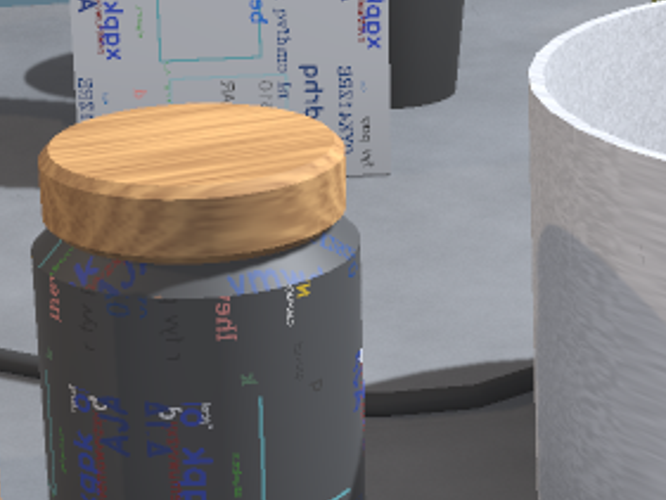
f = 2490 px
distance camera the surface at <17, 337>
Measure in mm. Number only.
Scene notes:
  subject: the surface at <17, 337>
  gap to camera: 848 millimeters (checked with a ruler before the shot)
848
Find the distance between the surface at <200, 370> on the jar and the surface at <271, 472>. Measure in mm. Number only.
33
